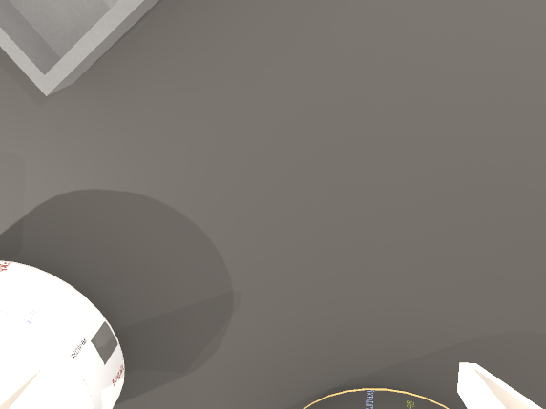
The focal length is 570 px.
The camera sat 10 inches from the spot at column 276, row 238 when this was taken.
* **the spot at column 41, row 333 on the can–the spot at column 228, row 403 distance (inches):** 4.2
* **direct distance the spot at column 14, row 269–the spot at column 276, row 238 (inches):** 5.1
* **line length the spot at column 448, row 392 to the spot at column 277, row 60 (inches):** 7
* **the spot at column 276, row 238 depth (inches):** 10
